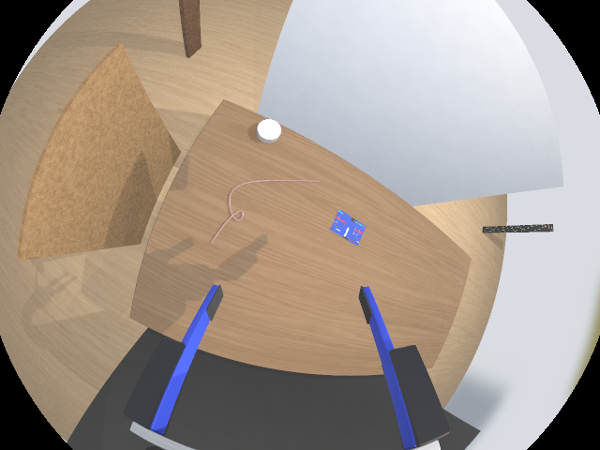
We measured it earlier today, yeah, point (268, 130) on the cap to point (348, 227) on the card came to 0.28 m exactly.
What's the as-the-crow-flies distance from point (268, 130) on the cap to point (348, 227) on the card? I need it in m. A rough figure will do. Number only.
0.28

